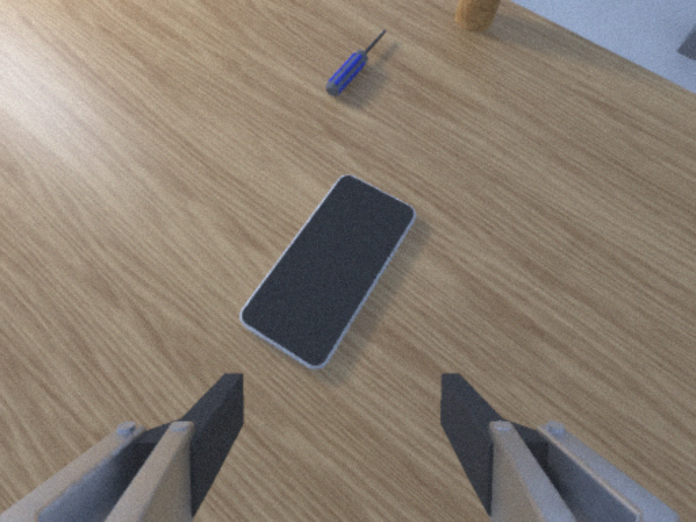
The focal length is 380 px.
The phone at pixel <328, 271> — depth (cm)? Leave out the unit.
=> 28.9
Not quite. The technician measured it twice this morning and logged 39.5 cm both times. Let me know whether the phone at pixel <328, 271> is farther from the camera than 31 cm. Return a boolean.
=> True
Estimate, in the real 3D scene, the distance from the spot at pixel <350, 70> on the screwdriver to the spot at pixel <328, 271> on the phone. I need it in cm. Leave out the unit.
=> 28.2
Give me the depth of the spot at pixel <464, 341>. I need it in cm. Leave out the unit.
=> 38.2
